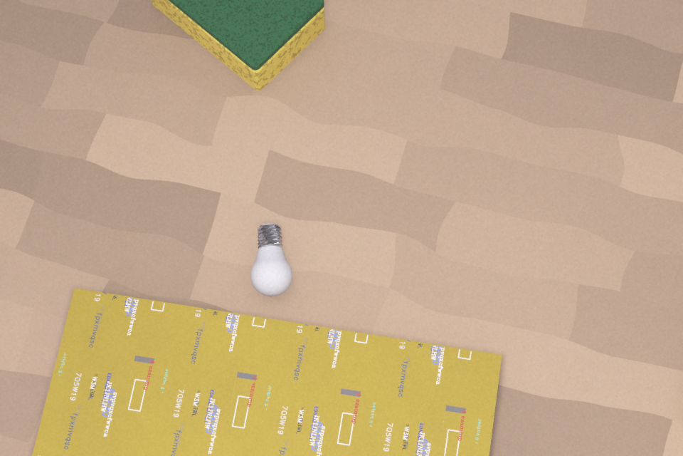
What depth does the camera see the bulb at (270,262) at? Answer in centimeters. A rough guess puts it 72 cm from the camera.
73.8 cm
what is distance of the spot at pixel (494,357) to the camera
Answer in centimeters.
71.3 cm
